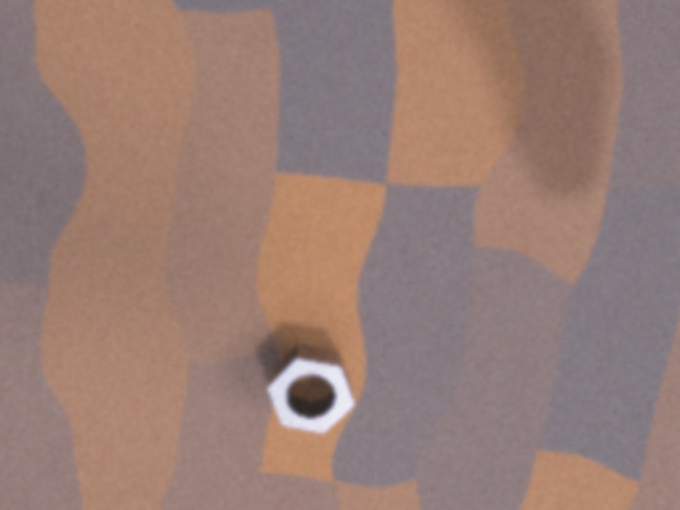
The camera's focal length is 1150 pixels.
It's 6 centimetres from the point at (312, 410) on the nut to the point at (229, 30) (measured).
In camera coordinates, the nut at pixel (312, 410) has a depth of 18 centimetres.
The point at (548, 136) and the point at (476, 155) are 1 centimetre apart.
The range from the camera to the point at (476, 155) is 17 centimetres.
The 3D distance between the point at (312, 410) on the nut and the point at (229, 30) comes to 6 centimetres.
